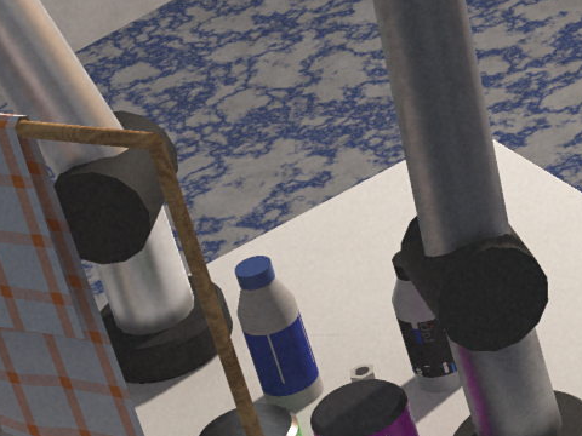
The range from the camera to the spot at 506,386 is 2.6 m.
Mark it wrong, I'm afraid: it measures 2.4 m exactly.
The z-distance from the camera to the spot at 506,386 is 2.4 m.
